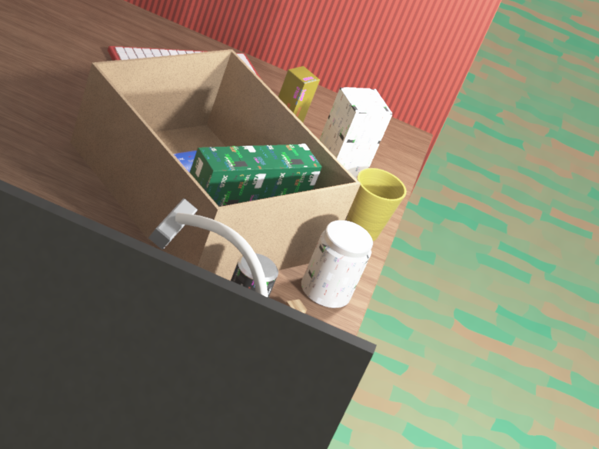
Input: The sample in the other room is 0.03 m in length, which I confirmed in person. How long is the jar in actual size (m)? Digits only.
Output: 0.15
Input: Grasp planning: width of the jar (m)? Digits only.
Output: 0.09
